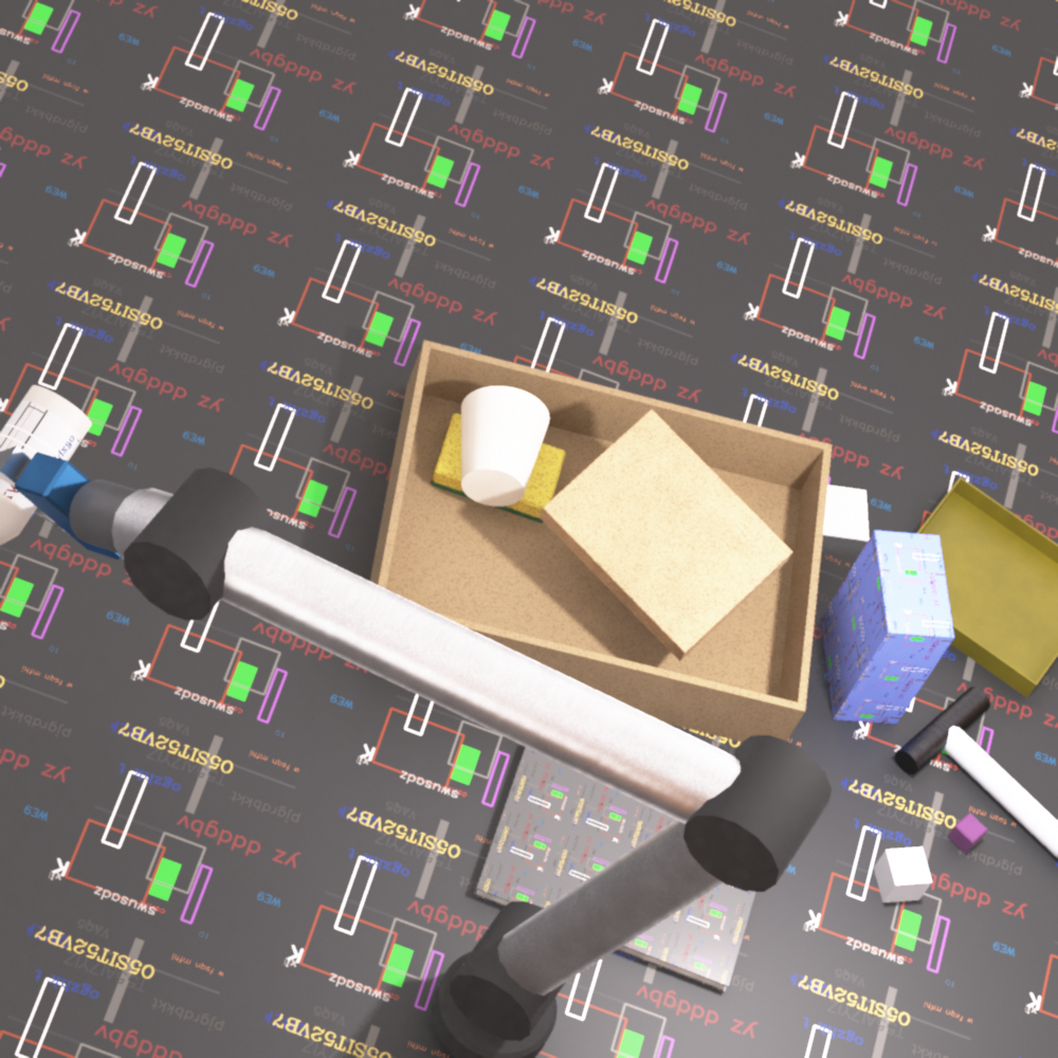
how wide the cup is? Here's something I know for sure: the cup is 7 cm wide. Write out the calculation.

Physical size = 7.0 cm, as given
No estimate is needed, so the answer is 7.0 cm.
